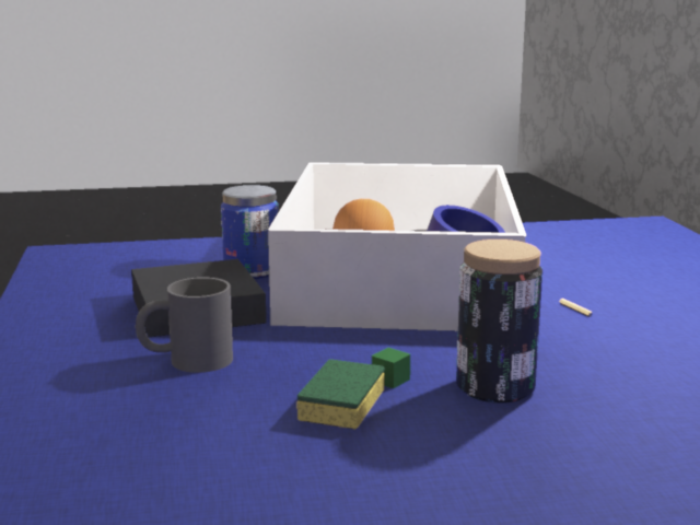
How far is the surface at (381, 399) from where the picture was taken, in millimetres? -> about 956 mm
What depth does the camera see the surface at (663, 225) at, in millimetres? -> about 1596 mm
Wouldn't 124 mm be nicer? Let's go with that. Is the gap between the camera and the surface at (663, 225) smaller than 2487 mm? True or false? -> true
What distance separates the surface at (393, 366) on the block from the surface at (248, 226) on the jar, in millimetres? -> about 401 mm
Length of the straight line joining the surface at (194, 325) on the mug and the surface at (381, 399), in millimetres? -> about 214 mm
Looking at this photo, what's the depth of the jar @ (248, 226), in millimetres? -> about 1295 mm
